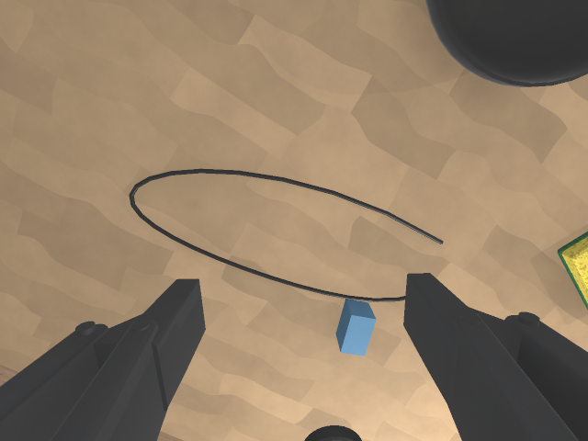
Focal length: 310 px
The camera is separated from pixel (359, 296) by 38.5 cm.
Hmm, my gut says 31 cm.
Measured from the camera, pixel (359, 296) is 38.5 cm away.
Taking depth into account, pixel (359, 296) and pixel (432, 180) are 16.1 cm apart.
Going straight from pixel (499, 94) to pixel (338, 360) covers 36.2 cm.
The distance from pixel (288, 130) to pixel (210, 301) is 22.3 cm.
